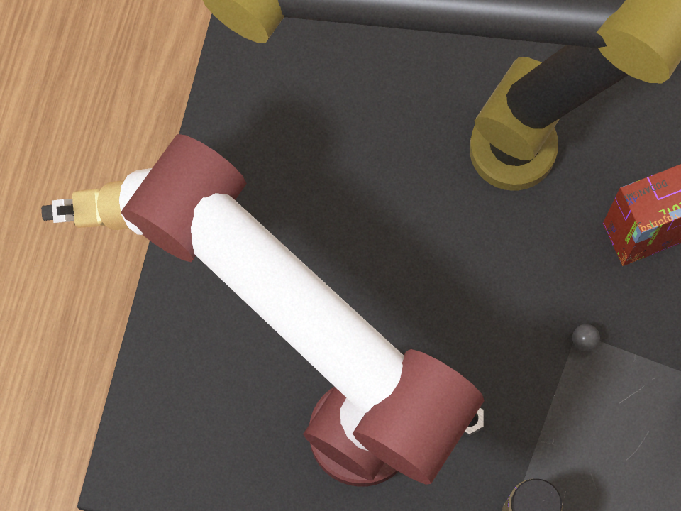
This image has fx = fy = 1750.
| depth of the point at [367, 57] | 8.2 feet. |
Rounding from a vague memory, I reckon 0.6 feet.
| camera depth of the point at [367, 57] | 8.2 feet. |
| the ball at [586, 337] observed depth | 7.7 feet. |
